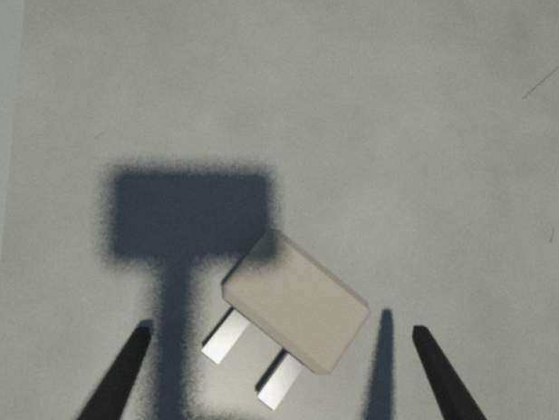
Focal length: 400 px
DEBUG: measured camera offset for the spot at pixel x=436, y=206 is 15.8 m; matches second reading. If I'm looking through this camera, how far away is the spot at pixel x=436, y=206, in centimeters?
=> That 15.8 m doesn't fit this picture. I'd estimate 15.8 cm.
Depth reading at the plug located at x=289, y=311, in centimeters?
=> 12.5 cm
